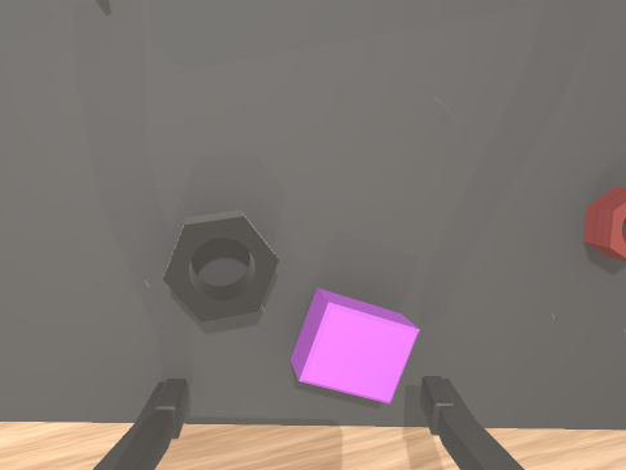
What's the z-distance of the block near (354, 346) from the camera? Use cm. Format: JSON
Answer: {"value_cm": 16}
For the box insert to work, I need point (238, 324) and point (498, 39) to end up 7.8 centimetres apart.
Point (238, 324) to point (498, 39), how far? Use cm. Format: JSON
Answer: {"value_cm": 14.3}
